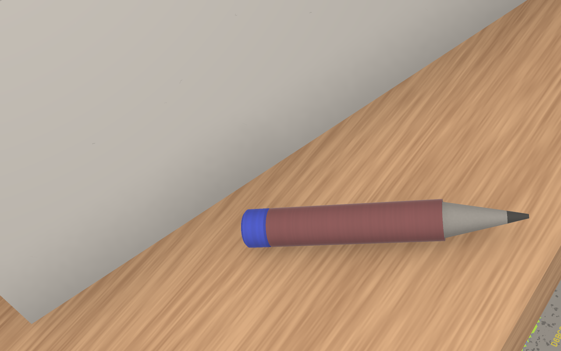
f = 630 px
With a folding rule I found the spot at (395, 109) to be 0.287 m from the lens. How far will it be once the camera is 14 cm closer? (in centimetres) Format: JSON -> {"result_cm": 14.7}
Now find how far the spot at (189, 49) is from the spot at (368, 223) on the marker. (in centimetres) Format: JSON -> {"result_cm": 9.1}
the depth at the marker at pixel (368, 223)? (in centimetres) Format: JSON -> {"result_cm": 23.1}
